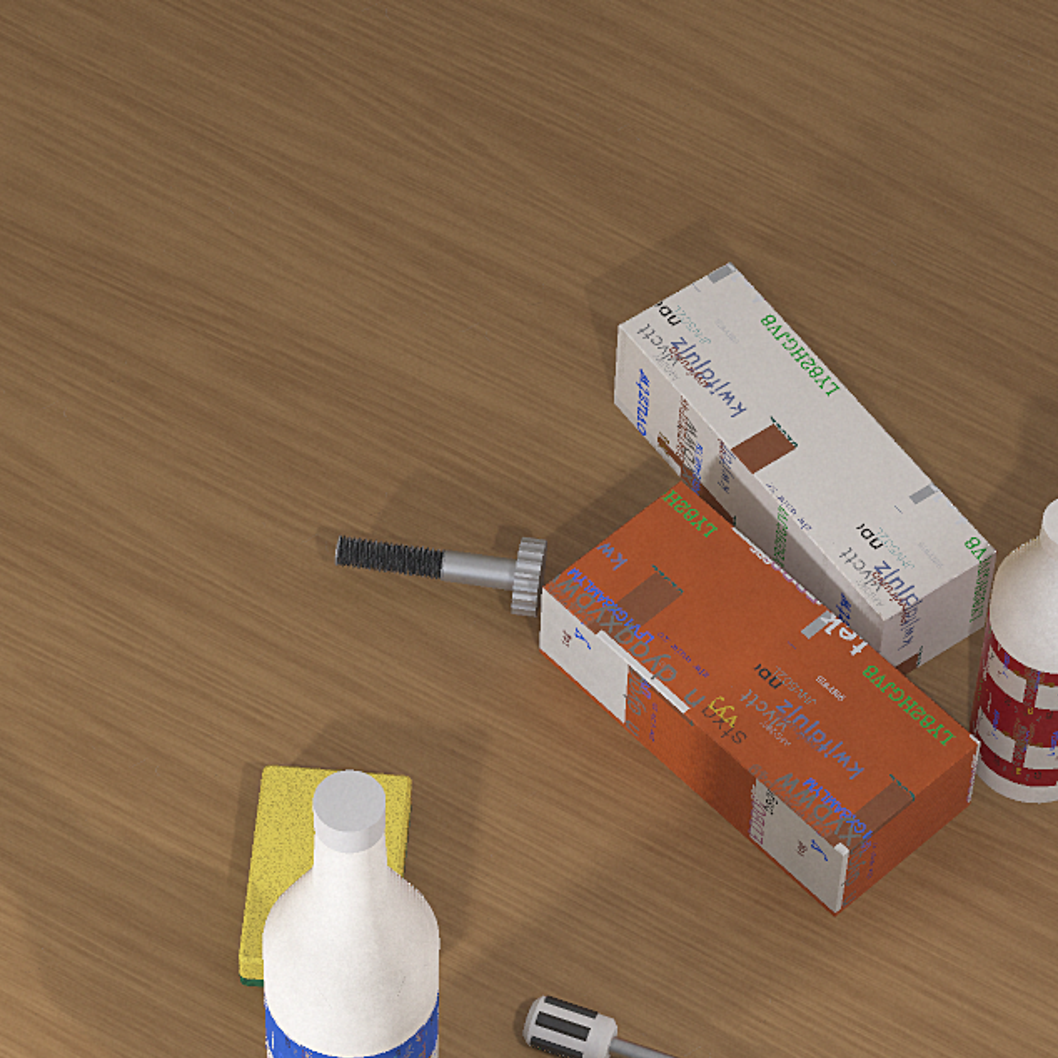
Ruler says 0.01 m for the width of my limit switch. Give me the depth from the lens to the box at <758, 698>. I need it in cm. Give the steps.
Real size ≈ 10.7 cm
Edges: (682, 778), (830, 612)
Apparent size = √((830 − 682)² + (778 − 612)²) = 222 px
Focal length ≈ 5360 px
Depth = focal length × real size / apparent size = 5360 × 10.7 / 222 = 258.3 cm
